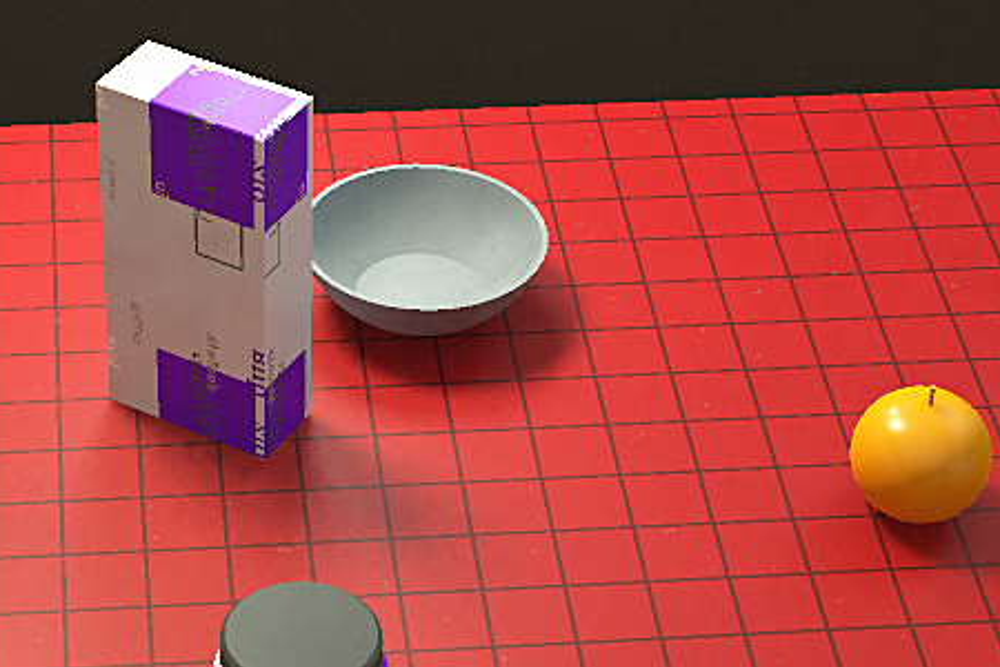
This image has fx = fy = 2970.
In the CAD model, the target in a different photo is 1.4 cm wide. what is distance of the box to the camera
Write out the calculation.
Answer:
Real size ≈ 9.8 cm
Edge pixels: (103, 251), (312, 251)
Size in the image = 312 − 103 = 209 px
Distance = focal length × real size ÷ size in the image = 2970 × 9.8 ÷ 209 = 139.3 cm
